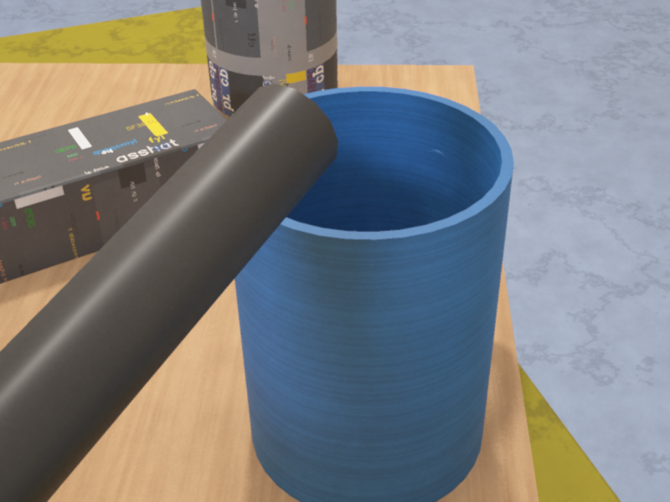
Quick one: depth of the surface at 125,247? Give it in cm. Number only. 16
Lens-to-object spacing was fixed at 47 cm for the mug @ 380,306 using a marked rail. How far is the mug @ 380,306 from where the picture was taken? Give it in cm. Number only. 47
